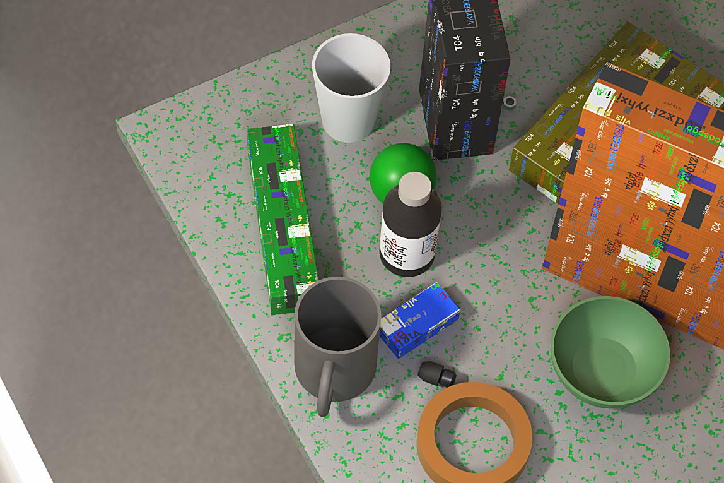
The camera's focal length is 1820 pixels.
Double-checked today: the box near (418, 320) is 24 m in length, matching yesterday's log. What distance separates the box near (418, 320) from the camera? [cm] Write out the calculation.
24 m can't be right, so I'll go by the picture.
True size ≈ 7.7 cm
Opposite edges: (385, 341), (450, 298)
Apparent size = √((450 - 385)² + (341 - 298)²) = 78 px
Depth = focal length × true size / apparent size = 1820 × 7.7 / 78 = 179.7 cm
